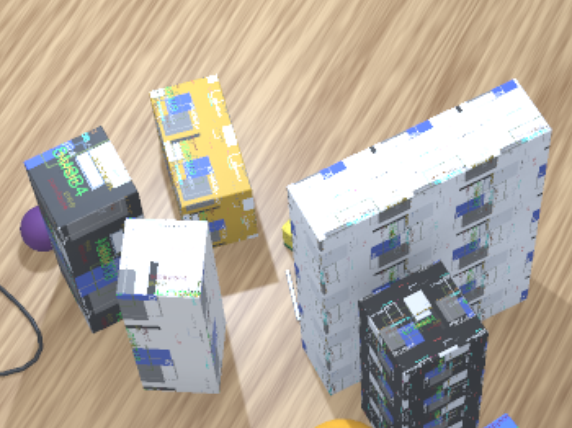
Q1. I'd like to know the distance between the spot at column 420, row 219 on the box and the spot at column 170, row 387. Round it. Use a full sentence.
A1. The 3D distance between the spot at column 420, row 219 on the box and the spot at column 170, row 387 comes to 0.3 m.

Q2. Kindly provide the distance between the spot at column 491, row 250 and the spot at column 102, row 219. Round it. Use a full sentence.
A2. The direct distance between the spot at column 491, row 250 and the spot at column 102, row 219 works out to 0.3 m.

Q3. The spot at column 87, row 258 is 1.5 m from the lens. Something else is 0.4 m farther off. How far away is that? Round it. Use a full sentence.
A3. It works out to 1.9 m.

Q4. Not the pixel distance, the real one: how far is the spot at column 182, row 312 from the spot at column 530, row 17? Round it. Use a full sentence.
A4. In the real scene, the spot at column 182, row 312 and the spot at column 530, row 17 are separated by 0.5 m, point to point.

